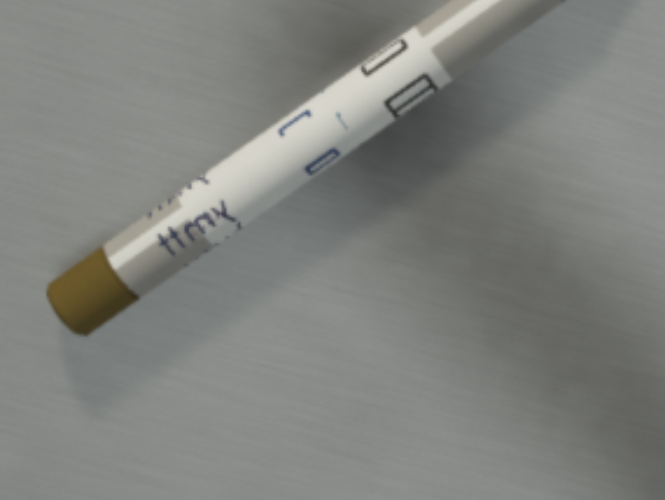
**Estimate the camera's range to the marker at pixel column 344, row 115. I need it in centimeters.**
Approximately 33.6 centimeters

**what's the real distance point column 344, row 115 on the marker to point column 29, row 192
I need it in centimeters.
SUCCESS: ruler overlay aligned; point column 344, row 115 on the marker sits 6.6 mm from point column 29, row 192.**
I think there's been a mix-up: it looks like 6.6 centimeters, not 6.6 mm.

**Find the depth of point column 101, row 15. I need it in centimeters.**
Approximately 34.5 centimeters

